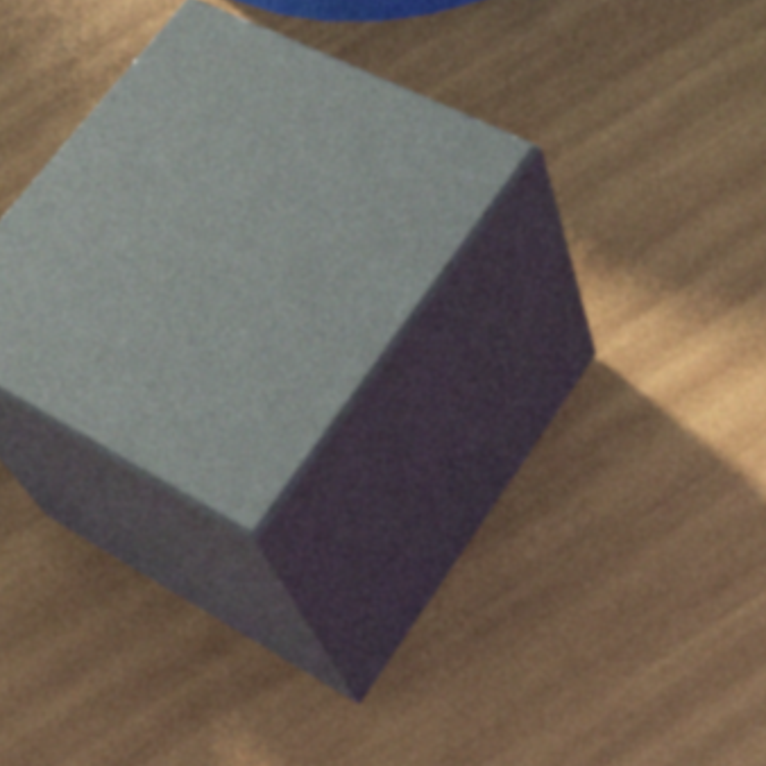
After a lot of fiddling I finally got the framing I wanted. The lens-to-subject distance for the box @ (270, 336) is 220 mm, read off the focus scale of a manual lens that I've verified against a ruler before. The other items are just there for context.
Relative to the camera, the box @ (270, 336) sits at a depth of 220 mm.
